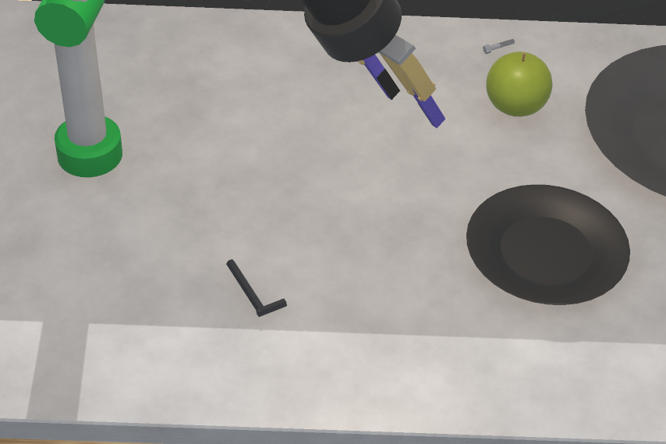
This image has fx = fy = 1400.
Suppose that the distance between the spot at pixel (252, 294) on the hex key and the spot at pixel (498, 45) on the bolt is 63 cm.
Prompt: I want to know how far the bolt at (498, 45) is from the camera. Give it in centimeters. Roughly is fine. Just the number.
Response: 216

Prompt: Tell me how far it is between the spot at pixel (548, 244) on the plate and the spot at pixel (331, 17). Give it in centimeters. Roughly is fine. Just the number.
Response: 49

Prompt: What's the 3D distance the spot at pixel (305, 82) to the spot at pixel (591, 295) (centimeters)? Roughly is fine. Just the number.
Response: 57

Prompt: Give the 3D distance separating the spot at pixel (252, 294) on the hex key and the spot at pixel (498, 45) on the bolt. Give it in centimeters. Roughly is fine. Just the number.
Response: 63

